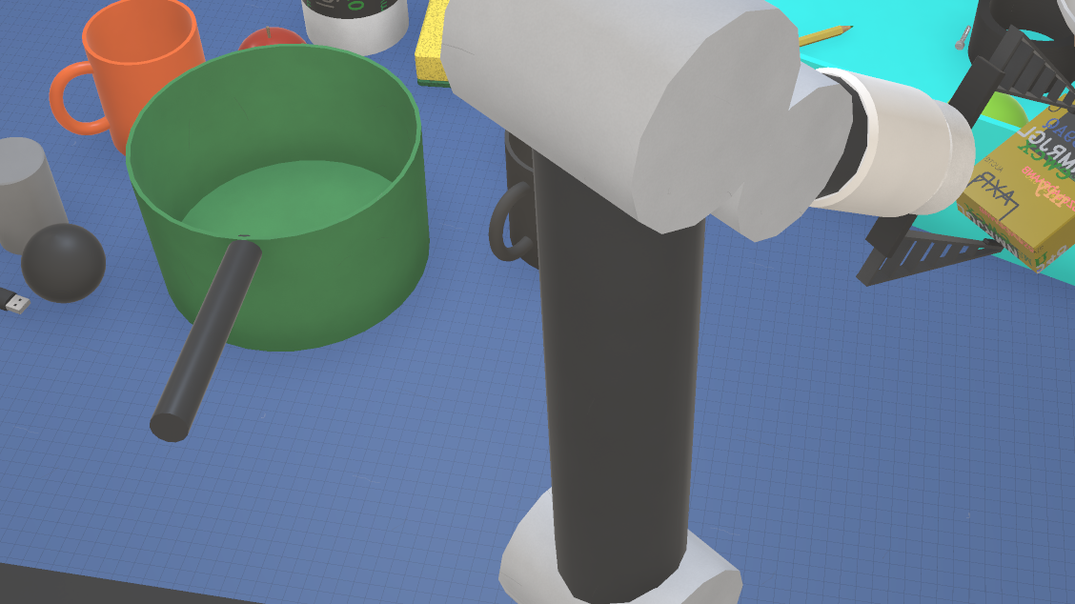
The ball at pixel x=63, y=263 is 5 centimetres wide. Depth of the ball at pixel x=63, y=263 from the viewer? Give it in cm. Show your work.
Physical size = 5.0 cm, as given
Endpoints: (21, 262), (105, 262)
Apparent size = 105 - 21 = 84 px
Focal length ≈ 1530 px
Distance = focal length × physical size / apparent size = 1530 × 5.0 / 84 = 91.1 cm
